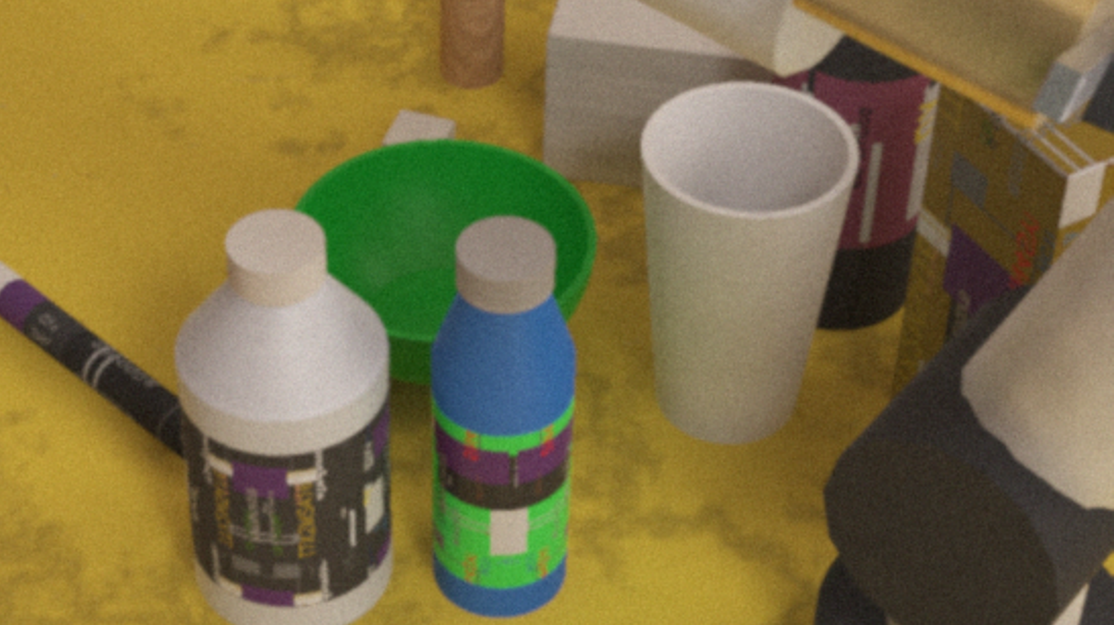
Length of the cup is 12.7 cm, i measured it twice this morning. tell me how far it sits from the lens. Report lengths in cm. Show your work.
True size ≈ 12.7 cm (your figure)
Edge pixels: (750, 84), (750, 440)
Size in pixels = 440 − 84 = 356 px
Focal length ≈ 2700 px
Distance from the camera = focal length × true size ÷ size in pixels = 2700 × 12.7 ÷ 356 = 96.3 cm
